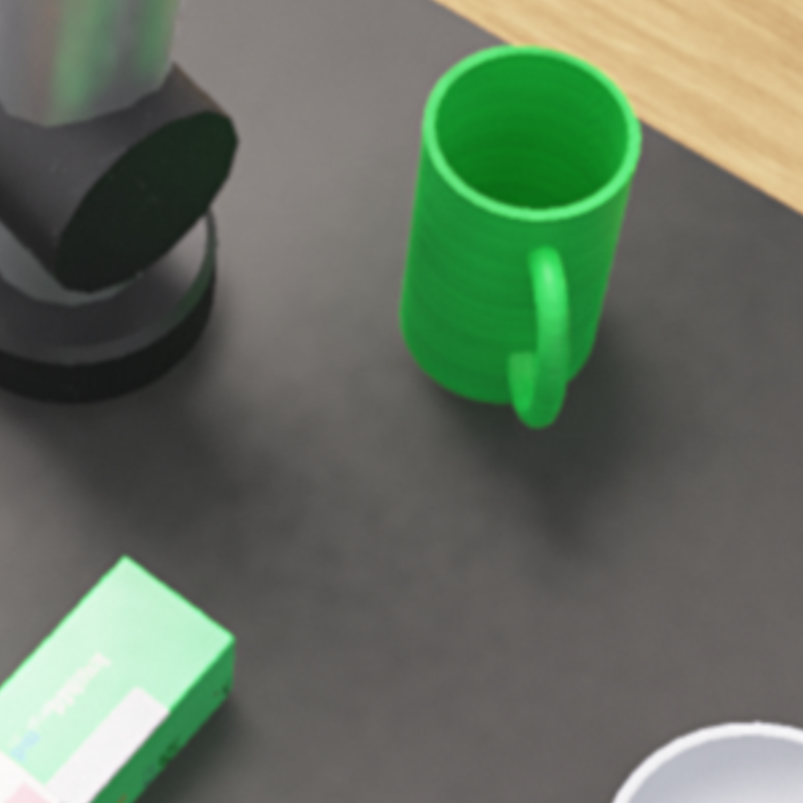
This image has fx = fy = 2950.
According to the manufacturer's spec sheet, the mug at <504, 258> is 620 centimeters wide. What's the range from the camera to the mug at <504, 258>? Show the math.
620 centimeters can't be right, so I'll go by the picture.
True size ~ 6.6 cm
Endpoints: (414, 207), (612, 254)
Size in pixels = sqrt((612 - 414)**2 + (254 - 207)**2) = 204 px
Depth = focal length * true size / size in pixels = 2950 * 6.6 / 204 = 95.4 cm
